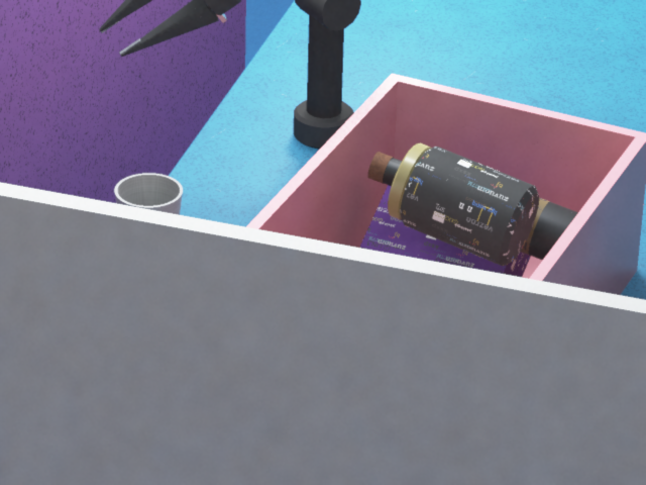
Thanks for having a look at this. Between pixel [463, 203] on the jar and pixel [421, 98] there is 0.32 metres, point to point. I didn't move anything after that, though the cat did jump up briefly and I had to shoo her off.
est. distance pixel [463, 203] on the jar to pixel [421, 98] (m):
0.32
